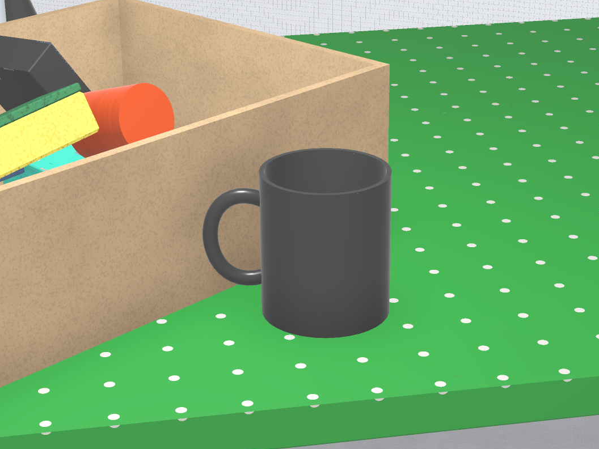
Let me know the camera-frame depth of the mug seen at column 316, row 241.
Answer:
88.1 cm
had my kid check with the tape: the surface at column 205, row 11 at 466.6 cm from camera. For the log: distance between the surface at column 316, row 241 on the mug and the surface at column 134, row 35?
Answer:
40.4 cm
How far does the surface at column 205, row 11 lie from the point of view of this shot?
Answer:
466.6 cm
